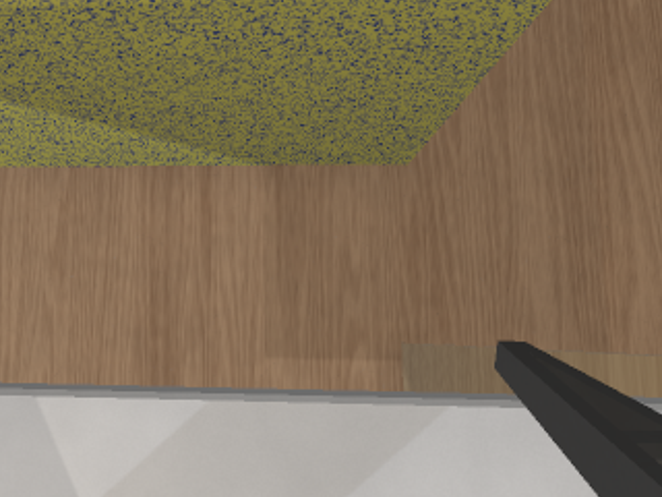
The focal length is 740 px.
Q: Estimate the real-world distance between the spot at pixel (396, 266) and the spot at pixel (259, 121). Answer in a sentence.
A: That's roughly 0.362m.
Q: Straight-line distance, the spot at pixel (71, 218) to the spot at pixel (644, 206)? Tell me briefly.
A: roughly 0.884m
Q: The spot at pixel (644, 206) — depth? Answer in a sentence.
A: The camera is 1.23m from the spot at pixel (644, 206).
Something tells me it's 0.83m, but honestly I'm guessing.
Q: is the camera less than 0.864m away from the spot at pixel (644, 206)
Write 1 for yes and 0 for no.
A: 0
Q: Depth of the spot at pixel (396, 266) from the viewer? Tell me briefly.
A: Depth: 1.18m.
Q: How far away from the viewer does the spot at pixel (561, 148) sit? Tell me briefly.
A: 1.228m.
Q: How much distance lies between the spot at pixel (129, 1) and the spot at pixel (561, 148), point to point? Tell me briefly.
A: Somewhere around 0.831m.
